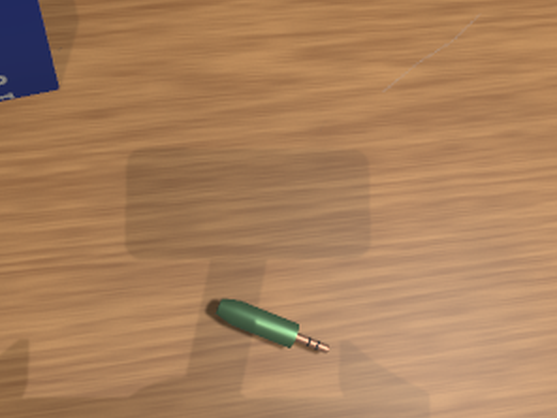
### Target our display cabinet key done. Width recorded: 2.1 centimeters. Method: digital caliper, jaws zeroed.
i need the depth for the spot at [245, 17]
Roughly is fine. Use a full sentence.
The spot at [245, 17] has a depth from the camera of 32 centimeters.

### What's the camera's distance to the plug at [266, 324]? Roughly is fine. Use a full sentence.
Seen from the camera, the plug at [266, 324] lies at a depth of 28 centimeters.

